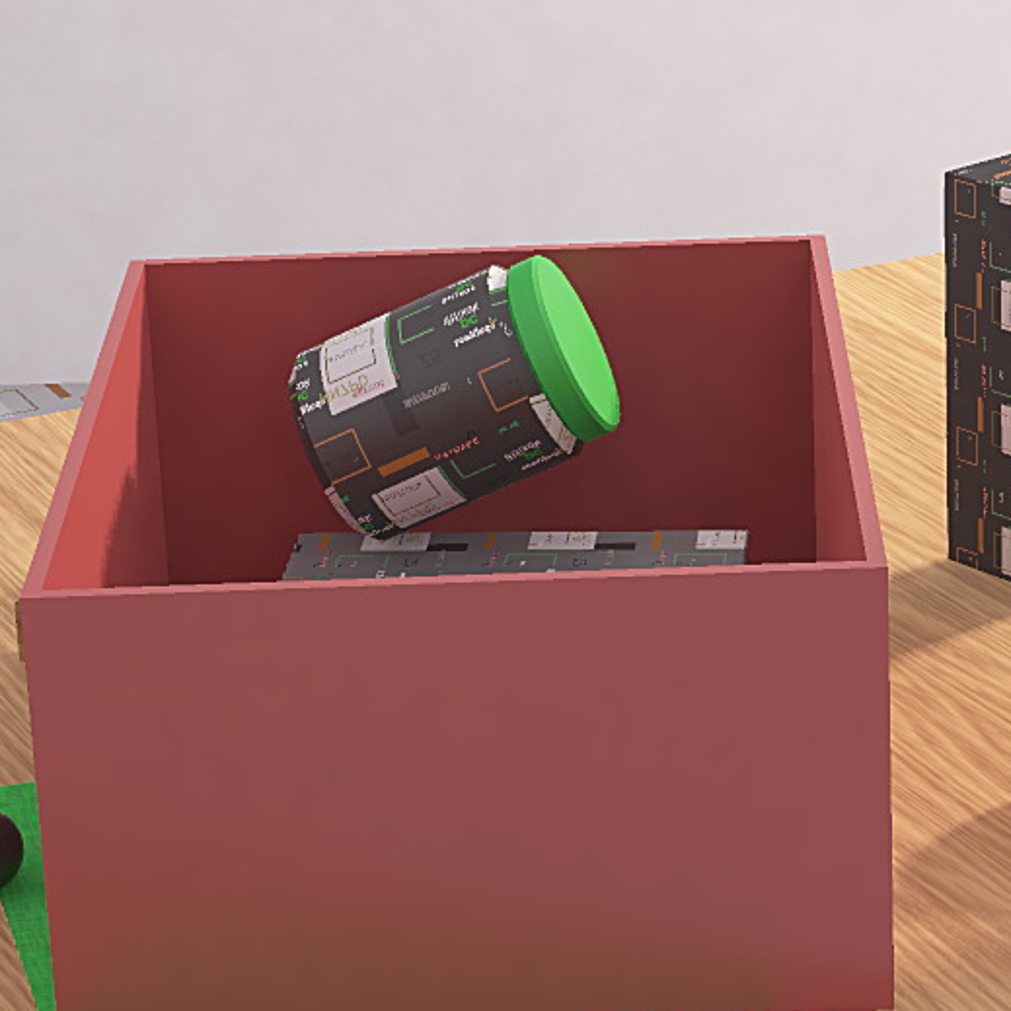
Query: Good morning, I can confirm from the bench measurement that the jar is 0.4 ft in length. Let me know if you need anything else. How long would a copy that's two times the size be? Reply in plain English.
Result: That would be 0.8 ft.
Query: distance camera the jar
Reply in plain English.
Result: That's 5.3 ft.
